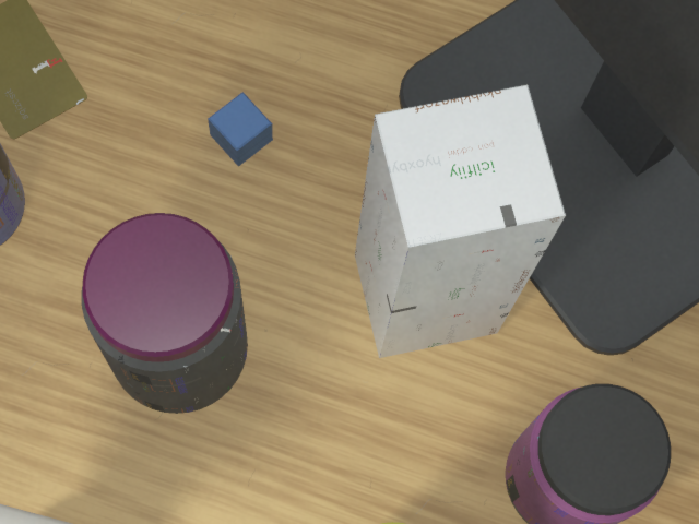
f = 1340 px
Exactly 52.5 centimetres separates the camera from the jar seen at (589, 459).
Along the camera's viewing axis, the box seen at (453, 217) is 46.8 centimetres out.
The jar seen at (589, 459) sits 52.5 centimetres from the camera.
